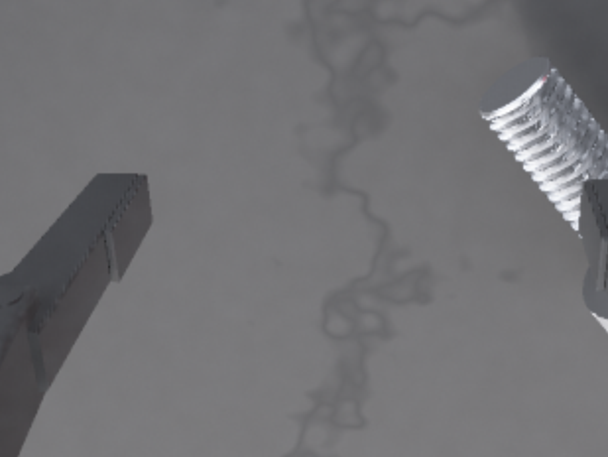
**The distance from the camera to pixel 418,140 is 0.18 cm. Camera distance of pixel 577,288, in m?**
0.195 m

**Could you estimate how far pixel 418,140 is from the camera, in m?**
0.18 cm can't be right. It looks like about 0.182 m.

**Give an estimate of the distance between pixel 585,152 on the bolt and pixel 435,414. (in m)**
0.085 m

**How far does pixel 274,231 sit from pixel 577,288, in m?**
0.066 m

